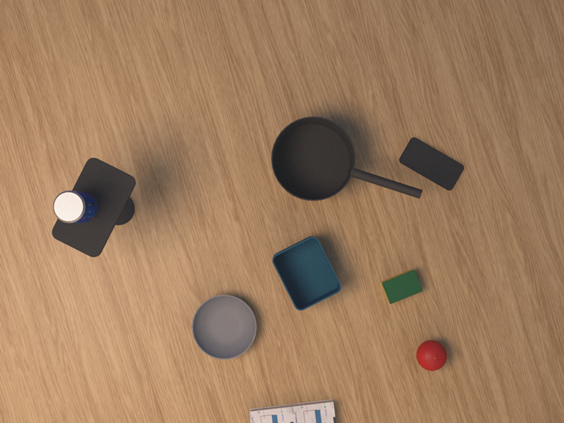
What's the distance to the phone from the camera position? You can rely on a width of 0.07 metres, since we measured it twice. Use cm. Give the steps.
True size ~ 7.0 cm (from the question)
Endpoints: (424, 176), (438, 151)
Size in pixels = sqrt((438 - 424)**2 + (176 - 151)**2) = 29 px
Focal length ~ 870 px
Distance = focal length * true size / size in pixels = 870 * 7.0 / 29 = 210.0 cm
